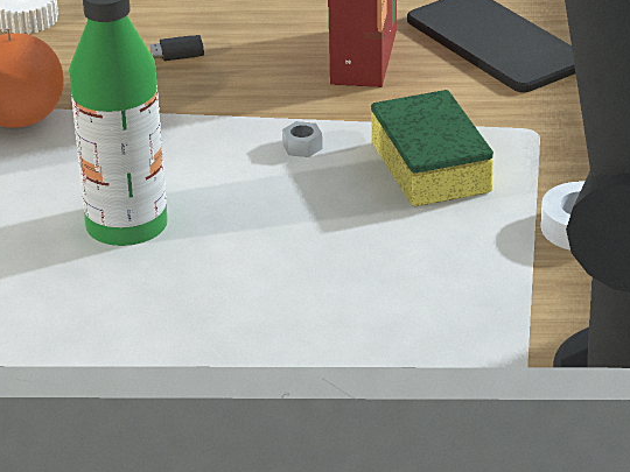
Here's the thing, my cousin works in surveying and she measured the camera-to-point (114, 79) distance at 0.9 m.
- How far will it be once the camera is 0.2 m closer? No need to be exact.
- 0.7 m
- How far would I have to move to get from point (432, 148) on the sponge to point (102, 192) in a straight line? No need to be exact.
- 0.16 m
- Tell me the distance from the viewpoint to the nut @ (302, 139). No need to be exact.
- 1.01 m
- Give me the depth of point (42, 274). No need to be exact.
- 0.93 m
